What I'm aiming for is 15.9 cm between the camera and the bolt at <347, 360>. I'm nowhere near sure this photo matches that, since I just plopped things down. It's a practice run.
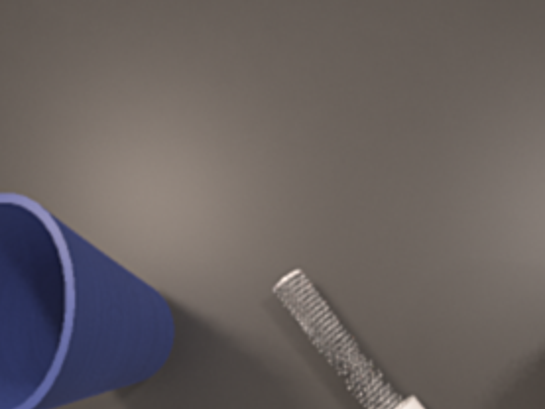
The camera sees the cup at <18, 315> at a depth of 19.7 cm.
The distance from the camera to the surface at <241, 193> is 25.4 cm.
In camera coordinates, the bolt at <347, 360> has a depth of 20.1 cm.
